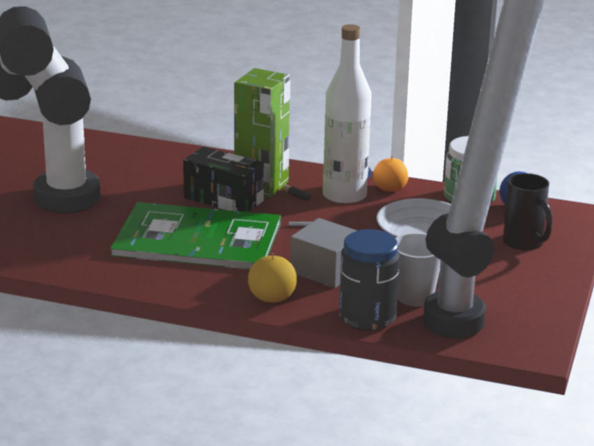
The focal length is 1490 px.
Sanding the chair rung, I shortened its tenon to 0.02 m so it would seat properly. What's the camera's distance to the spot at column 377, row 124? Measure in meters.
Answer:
5.11 m.
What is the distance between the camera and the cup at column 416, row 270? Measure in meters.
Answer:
2.2 m.
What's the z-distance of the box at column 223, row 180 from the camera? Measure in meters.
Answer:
2.48 m.
